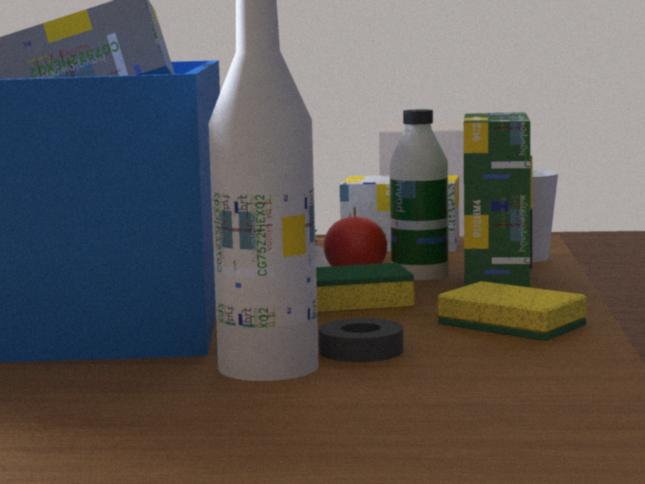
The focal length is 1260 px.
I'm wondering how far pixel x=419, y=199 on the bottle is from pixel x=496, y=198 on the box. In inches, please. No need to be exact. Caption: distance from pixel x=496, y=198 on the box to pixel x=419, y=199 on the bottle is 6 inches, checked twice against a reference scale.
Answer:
6 inches
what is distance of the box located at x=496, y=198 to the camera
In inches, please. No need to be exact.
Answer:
The camera is 52 inches from the box located at x=496, y=198.
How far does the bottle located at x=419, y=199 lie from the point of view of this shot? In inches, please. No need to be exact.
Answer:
58 inches.
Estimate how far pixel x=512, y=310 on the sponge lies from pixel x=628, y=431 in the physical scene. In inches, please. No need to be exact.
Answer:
Straight line: 11 inches.
